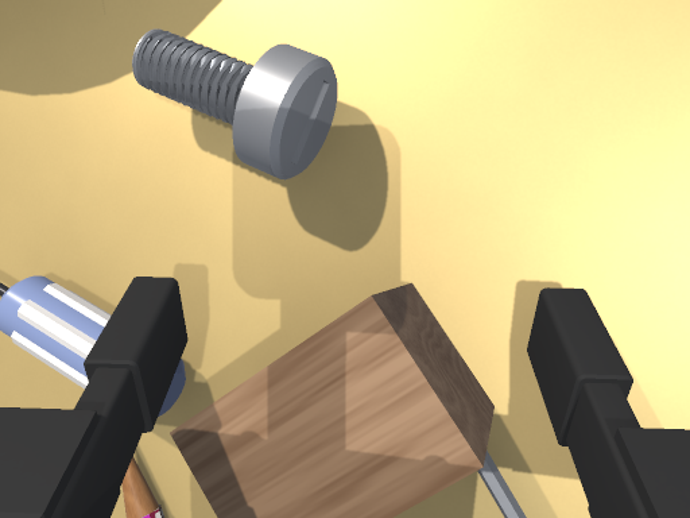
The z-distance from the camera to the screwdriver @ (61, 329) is 15.9 cm.
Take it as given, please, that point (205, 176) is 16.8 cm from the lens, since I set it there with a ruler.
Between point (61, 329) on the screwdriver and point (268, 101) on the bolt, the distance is 8.5 cm.
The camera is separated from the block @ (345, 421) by 11.3 cm.
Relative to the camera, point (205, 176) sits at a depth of 16.8 cm.
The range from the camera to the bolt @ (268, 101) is 12.9 cm.
